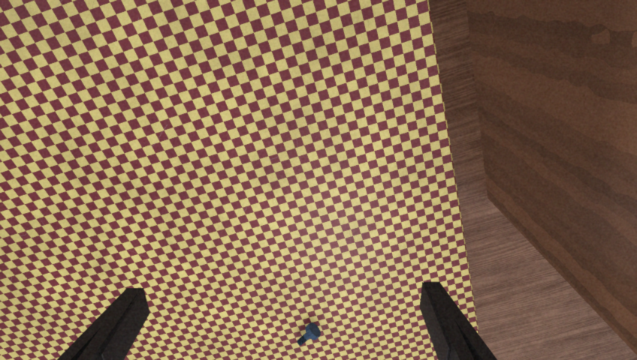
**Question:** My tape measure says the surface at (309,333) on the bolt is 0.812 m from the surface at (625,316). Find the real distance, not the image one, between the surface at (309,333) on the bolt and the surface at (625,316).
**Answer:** 0.812 m

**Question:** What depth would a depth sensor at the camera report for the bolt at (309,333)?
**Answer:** ~0.583 m

